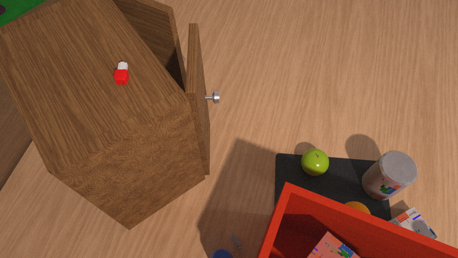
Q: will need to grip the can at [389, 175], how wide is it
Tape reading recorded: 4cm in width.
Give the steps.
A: Real span = 4.0 cm, as given
Answer: 4.0 cm
